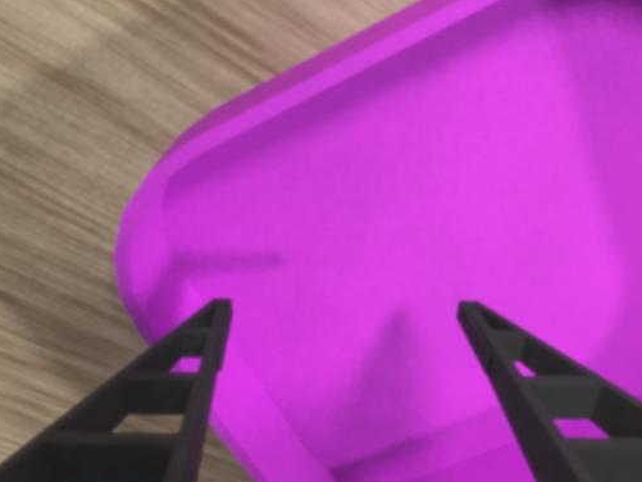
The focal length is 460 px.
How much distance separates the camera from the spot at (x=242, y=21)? approx. 108 mm
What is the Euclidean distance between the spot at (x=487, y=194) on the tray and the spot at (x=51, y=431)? approx. 115 mm
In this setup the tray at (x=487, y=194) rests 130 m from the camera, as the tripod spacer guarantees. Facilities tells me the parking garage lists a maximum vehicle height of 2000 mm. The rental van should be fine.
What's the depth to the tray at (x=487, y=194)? It looks closer to 131 mm, so I'd double-check that 130 m.
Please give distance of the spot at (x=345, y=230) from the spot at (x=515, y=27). approx. 67 mm
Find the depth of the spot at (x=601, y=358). approx. 162 mm
